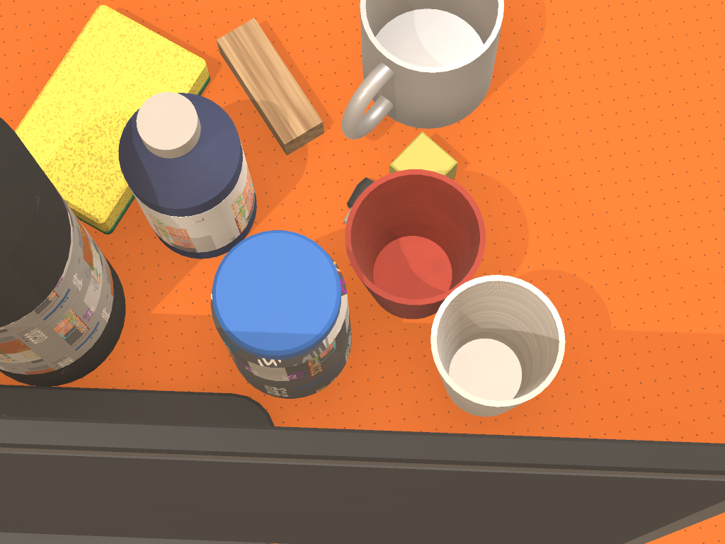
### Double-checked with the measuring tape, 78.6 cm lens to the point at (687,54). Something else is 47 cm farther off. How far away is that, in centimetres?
Going by the figure you gave, it's 125.6 cm.

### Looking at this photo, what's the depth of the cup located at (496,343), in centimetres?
Depth: 74.7 cm.

